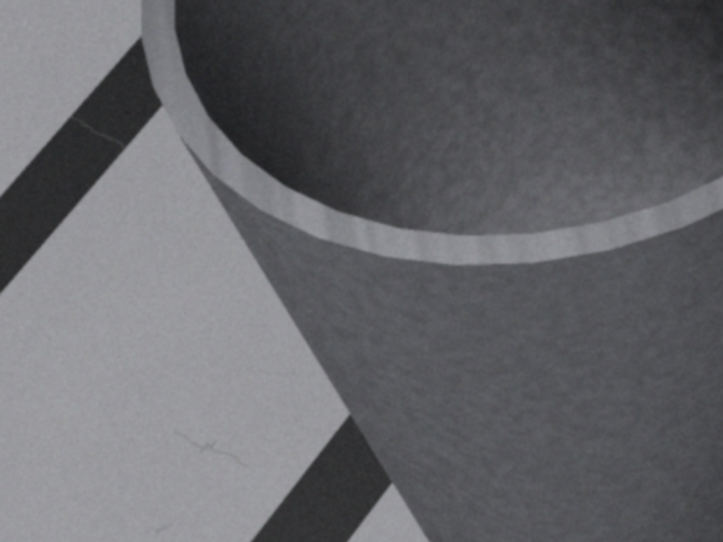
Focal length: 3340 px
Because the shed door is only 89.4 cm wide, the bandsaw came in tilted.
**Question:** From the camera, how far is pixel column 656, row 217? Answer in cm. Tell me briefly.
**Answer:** Approximately 26.9 cm.

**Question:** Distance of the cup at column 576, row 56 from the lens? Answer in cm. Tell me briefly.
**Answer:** 34.2 cm, roughly.

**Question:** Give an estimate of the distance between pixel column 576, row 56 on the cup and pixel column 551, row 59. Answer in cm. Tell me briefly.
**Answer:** About 0.3 cm.

